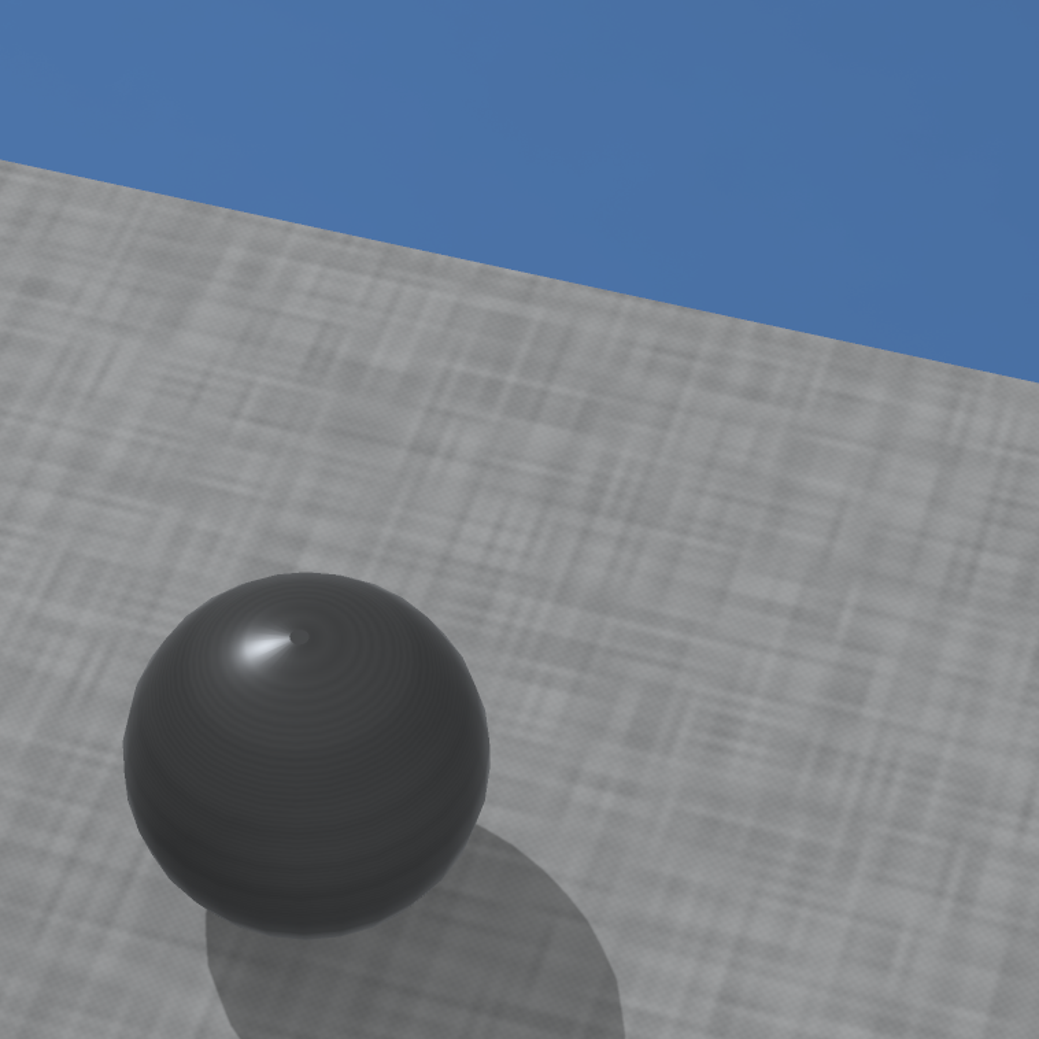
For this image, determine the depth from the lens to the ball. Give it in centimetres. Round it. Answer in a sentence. I'd say 39 cm.
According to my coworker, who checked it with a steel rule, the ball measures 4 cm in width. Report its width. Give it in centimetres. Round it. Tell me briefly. 4 cm wide.
